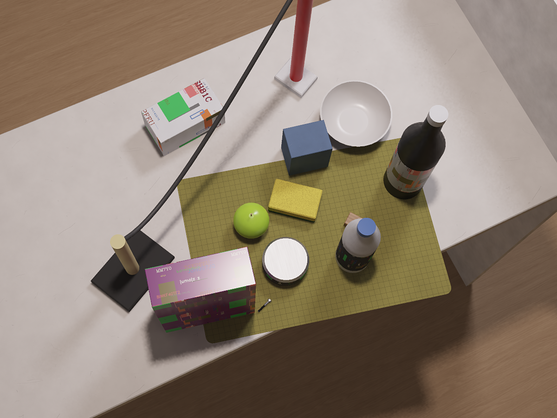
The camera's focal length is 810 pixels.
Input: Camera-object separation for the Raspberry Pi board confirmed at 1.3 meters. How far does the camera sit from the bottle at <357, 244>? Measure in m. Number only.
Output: 1.34
